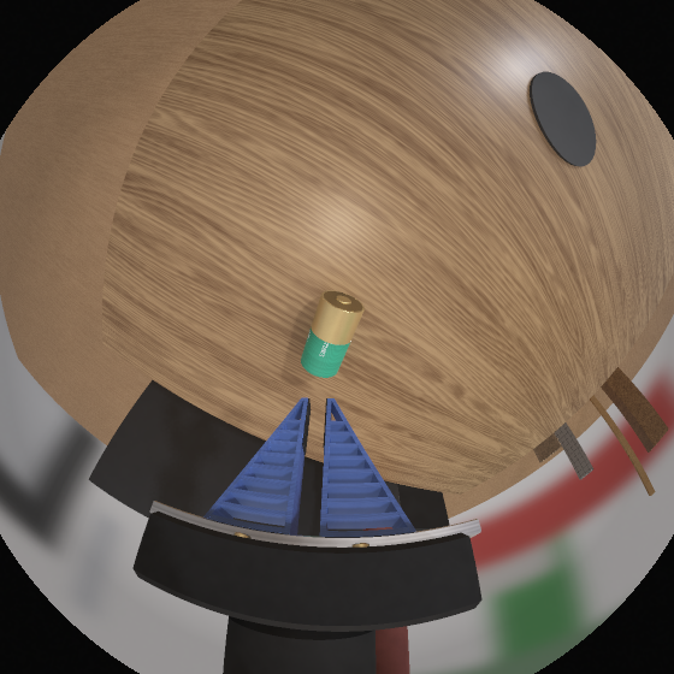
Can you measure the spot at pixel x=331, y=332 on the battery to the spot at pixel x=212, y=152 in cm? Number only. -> 16.5
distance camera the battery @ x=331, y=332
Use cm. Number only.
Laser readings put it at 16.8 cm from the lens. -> 16.8
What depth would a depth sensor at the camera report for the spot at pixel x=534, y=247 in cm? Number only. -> 15.6
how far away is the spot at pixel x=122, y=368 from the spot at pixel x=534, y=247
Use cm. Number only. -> 243.2
